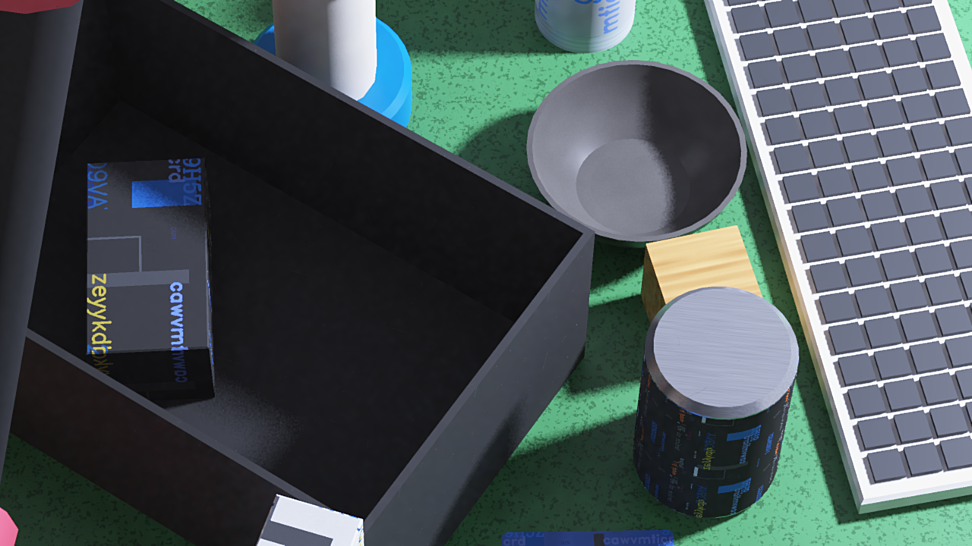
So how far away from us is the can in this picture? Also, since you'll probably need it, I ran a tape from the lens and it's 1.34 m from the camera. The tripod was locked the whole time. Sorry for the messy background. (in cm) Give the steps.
Depth = 134.0 cm (from the question)
So the depth is 134.0 cm.
